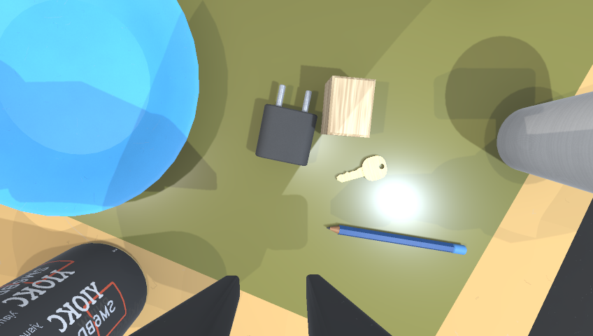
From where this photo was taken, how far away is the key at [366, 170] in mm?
Approx. 215 millimeters
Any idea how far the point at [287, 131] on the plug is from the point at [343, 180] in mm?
Approx. 59 millimeters
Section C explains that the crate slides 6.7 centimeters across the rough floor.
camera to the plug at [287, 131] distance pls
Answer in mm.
Approx. 192 millimeters
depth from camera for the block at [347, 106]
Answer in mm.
Approx. 177 millimeters
